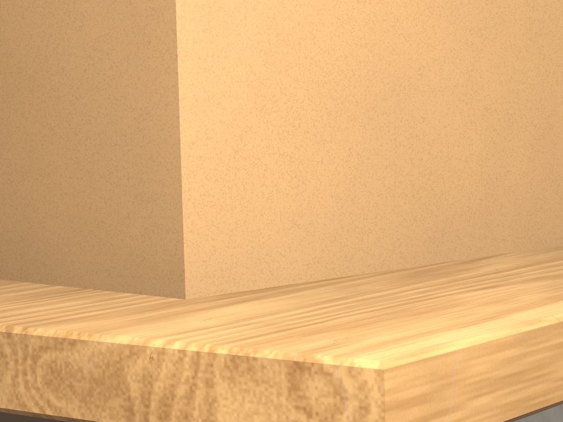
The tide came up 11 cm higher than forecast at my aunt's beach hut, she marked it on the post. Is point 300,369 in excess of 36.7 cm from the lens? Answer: Yes.
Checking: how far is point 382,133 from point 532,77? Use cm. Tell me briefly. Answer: The Euclidean distance from point 382,133 to point 532,77 measures 10.7 cm.
